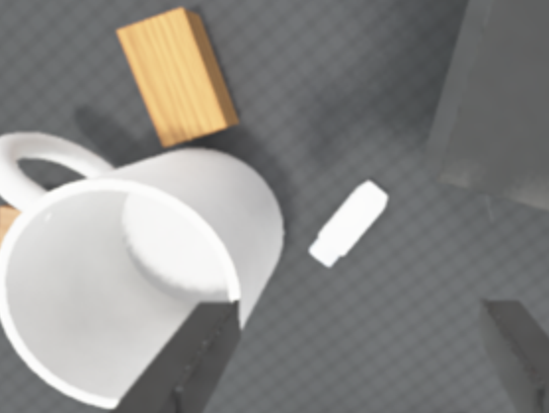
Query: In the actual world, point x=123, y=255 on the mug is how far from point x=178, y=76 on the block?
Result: 0.098 m
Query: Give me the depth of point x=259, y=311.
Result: 0.263 m
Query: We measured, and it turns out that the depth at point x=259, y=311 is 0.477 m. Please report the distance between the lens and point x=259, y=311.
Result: 0.477 m
